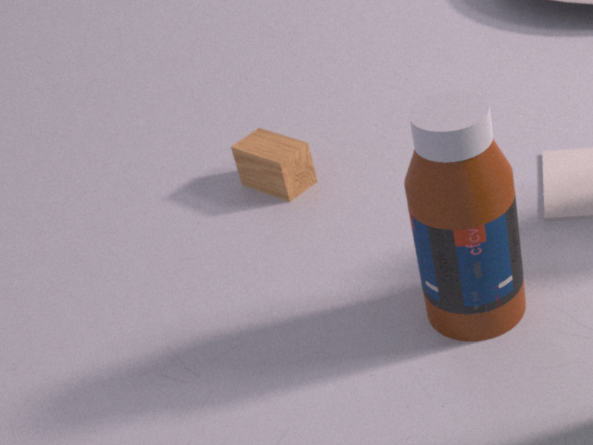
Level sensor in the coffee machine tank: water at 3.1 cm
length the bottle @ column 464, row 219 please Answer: 10.3 cm
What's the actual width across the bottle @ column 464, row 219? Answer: 4.1 cm
